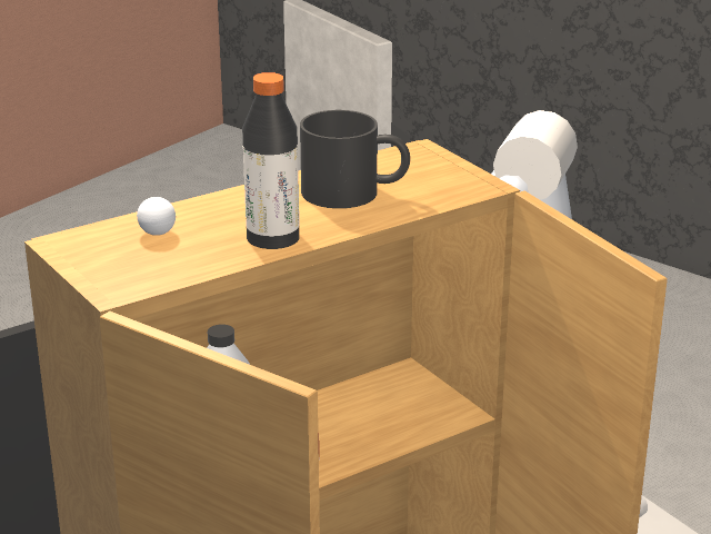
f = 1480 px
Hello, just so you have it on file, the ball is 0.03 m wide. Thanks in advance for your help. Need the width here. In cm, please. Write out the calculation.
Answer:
Actual size ≈ 3.0 cm, as given
No estimate is needed, so the answer is 3.0 cm.
